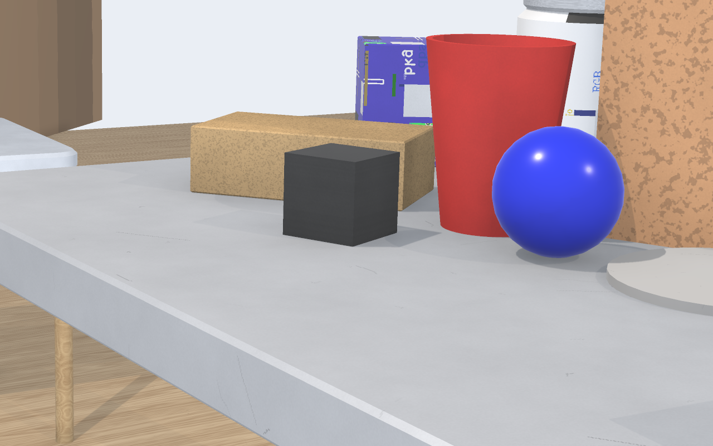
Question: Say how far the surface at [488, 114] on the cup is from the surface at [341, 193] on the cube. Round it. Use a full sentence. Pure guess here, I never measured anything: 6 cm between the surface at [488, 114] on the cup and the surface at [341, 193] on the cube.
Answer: From the surface at [488, 114] on the cup to the surface at [341, 193] on the cube it is 8 cm.

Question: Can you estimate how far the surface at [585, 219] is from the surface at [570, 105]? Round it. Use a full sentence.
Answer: A string stretched from the surface at [570, 105] to the surface at [585, 219] would measure 17 cm.

